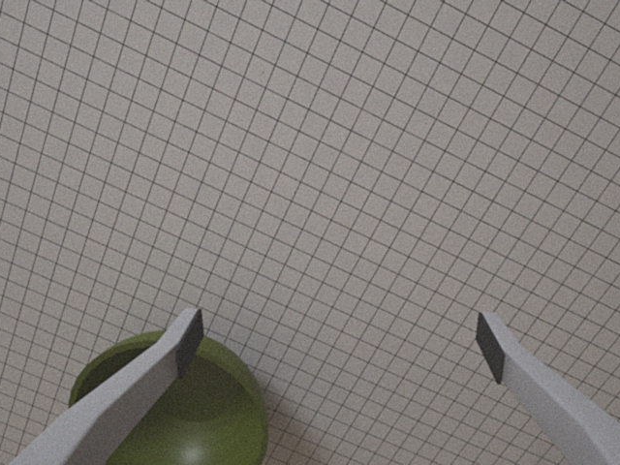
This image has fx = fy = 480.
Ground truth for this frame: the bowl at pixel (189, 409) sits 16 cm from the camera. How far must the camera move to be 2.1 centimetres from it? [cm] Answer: 13.9 centimetres
